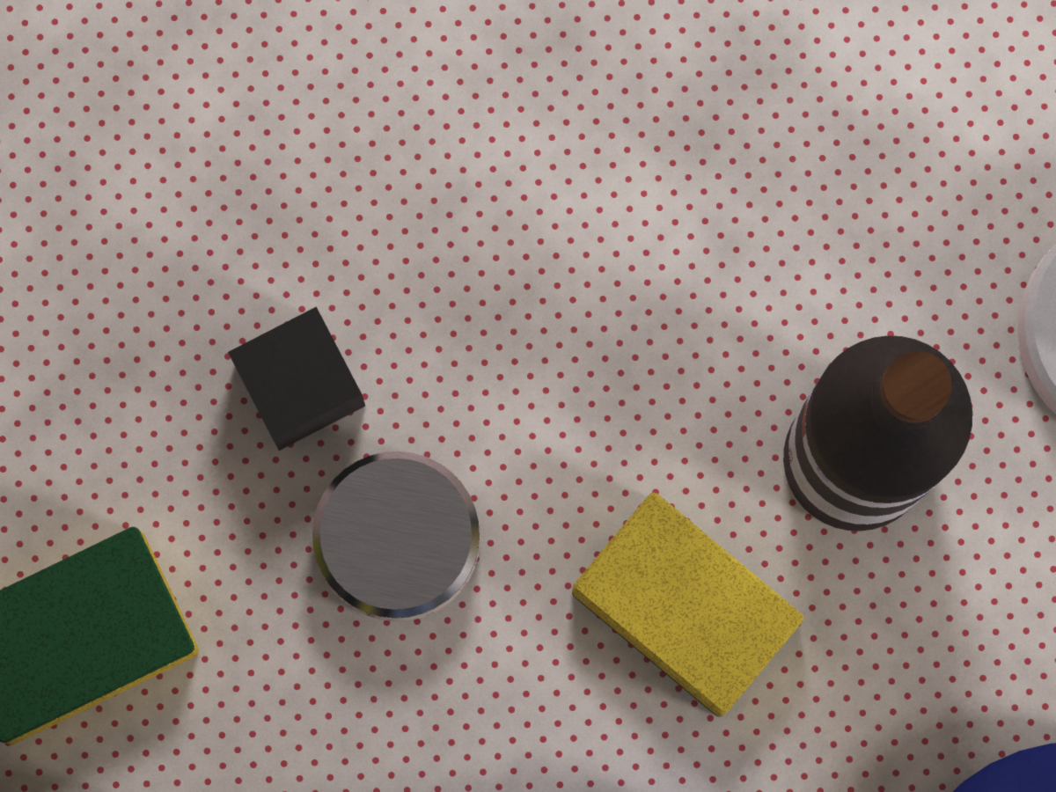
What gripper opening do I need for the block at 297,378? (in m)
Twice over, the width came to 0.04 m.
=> 0.04 m
